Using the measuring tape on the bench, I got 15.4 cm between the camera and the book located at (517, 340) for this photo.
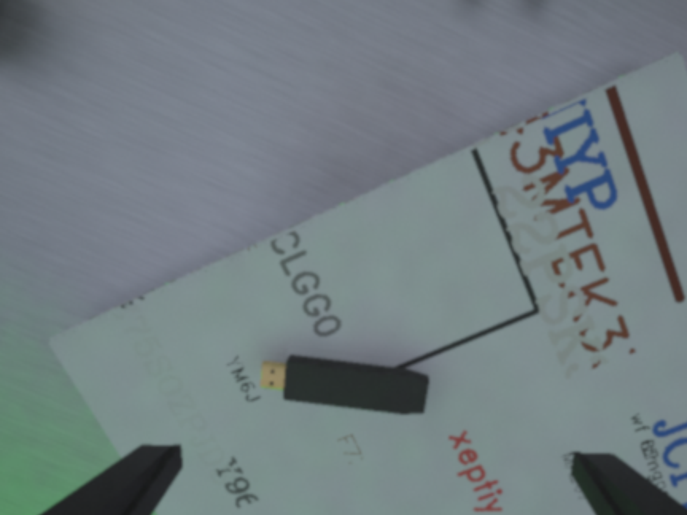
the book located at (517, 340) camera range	15.4 cm
